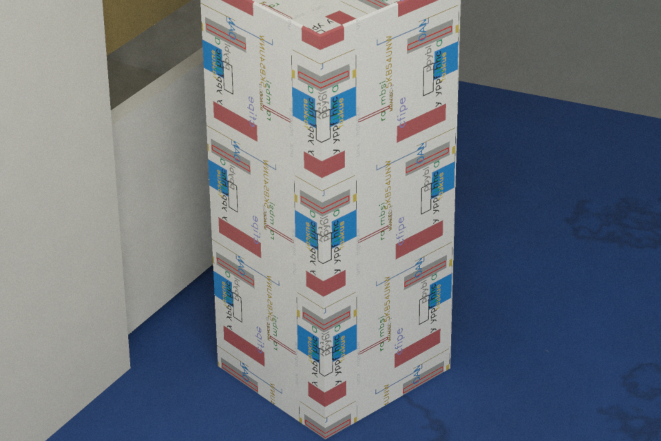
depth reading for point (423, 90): 77.5 cm.
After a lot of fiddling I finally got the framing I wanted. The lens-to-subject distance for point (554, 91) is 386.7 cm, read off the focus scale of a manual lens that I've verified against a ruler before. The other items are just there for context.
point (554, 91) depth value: 386.7 cm.
